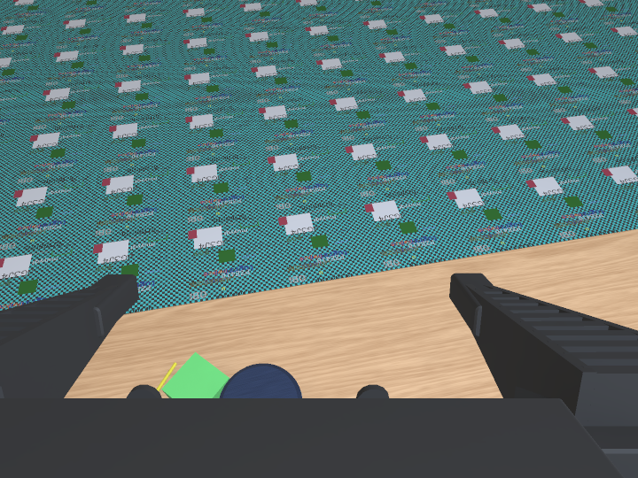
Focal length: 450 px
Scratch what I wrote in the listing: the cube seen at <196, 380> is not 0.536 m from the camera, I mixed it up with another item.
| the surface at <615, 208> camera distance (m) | 1.56 |
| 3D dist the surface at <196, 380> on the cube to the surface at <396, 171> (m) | 1.338 |
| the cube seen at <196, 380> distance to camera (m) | 0.462 |
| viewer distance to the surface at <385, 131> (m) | 1.804 |
